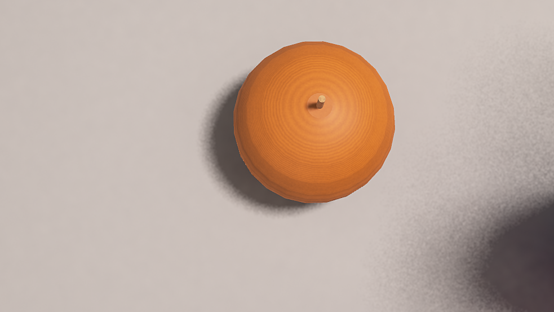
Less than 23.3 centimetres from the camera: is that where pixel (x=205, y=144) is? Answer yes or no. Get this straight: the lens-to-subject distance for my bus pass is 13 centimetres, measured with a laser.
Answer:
no
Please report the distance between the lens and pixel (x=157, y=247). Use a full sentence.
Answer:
Relative to the camera, pixel (x=157, y=247) sits at a depth of 29.6 centimetres.
